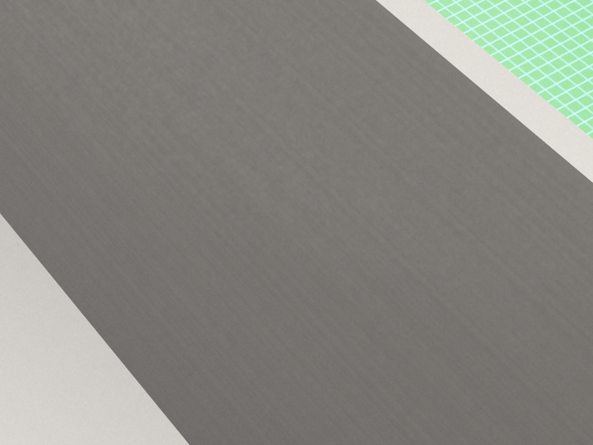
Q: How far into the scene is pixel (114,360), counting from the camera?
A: 0.5 metres
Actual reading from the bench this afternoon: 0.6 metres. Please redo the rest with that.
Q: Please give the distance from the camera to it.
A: 0.6 metres
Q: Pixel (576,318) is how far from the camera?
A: 0.32 metres
